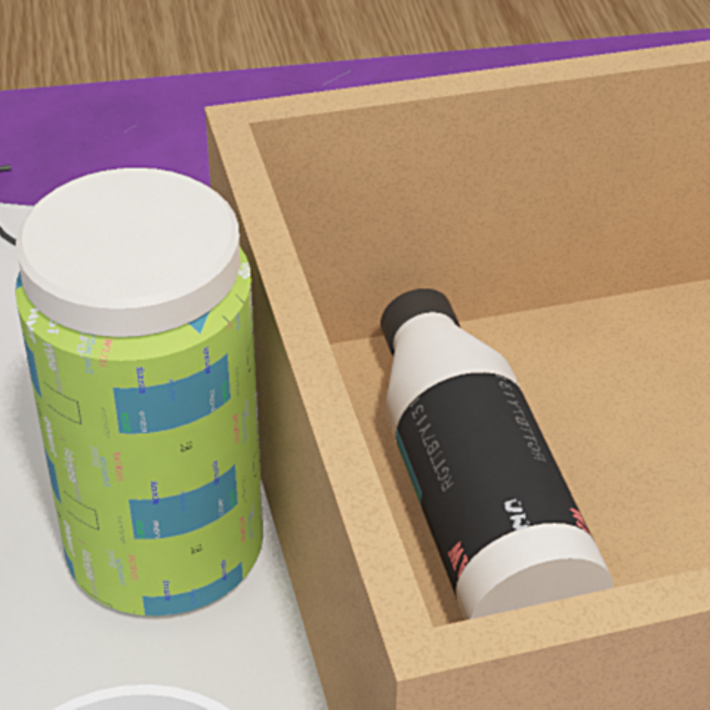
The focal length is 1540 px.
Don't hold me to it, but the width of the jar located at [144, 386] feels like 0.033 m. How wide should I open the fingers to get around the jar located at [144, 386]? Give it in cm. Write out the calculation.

Depth ≈ 49.2 cm
Endpoints: (34, 397), (255, 386)
Size in the image = √((255 − 34)² + (397 − 386)²) = 221 px
Physical size = depth × size in the image ÷ focal length = 49.2 × 221 ÷ 1540 = 7.1 cm
